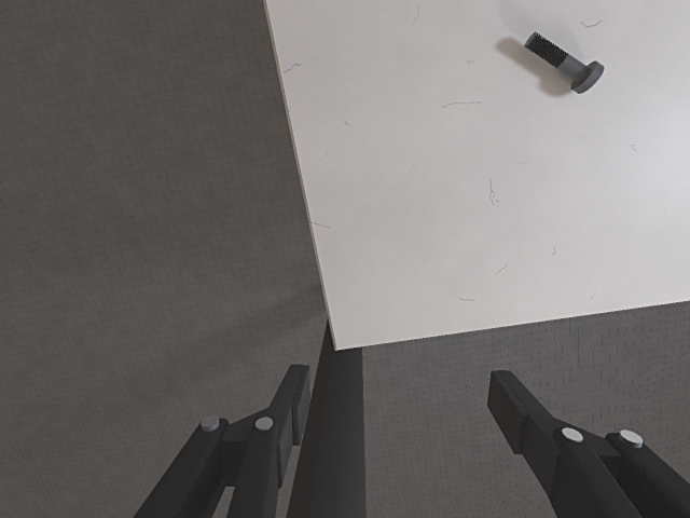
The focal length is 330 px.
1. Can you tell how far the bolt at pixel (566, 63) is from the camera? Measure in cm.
Around 17.2 centimetres.
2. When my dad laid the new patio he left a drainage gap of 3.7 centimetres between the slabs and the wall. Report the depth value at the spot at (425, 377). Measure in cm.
Around 124.4 centimetres.
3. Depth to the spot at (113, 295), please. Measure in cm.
Around 120.8 centimetres.
